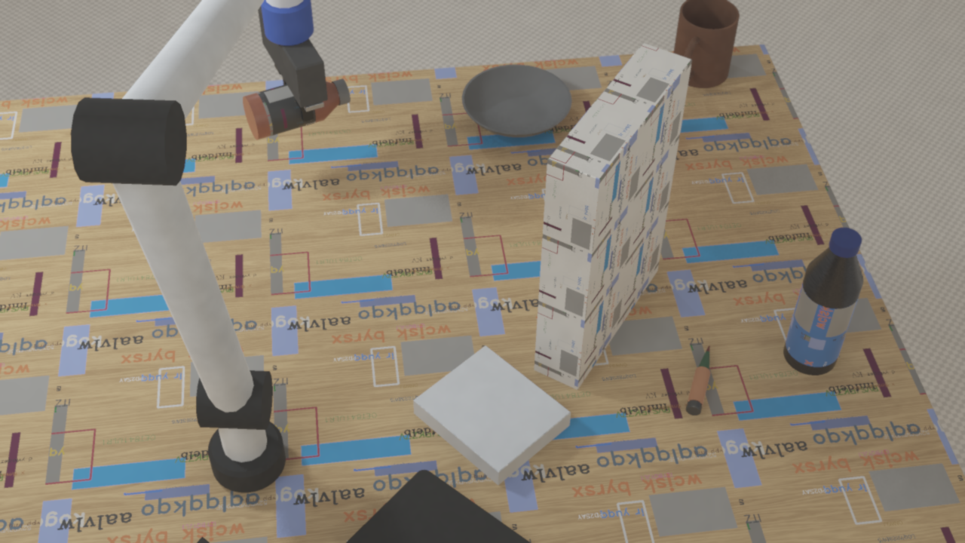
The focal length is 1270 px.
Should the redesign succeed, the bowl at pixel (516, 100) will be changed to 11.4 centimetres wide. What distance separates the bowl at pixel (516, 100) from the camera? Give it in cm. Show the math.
Real span: about 14.3 cm
Opposite edges: (462, 100), (571, 100)
Span in the image = 571 - 462 = 109 px
Depth = focal length * real span / span in the image = 1270 * 14.3 / 109 = 166.6 cm
